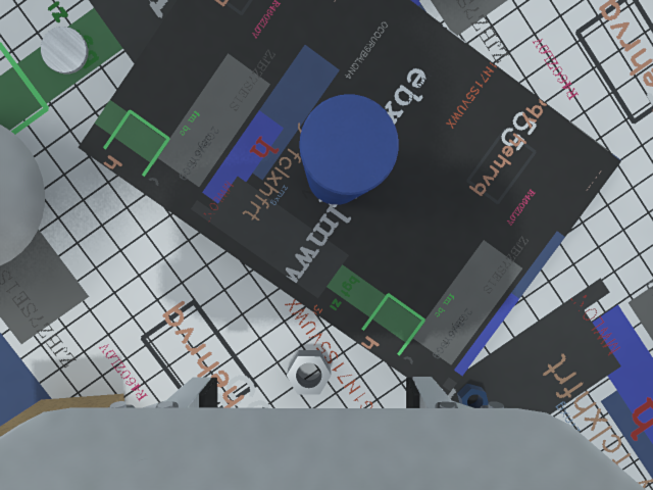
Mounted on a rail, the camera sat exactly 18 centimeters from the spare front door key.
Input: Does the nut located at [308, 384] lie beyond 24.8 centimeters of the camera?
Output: no
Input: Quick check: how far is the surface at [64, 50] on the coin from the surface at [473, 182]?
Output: 20.7 centimeters
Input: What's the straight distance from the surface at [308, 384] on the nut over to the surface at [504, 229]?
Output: 12.3 centimeters
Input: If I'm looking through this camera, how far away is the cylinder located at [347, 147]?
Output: 11.2 centimeters
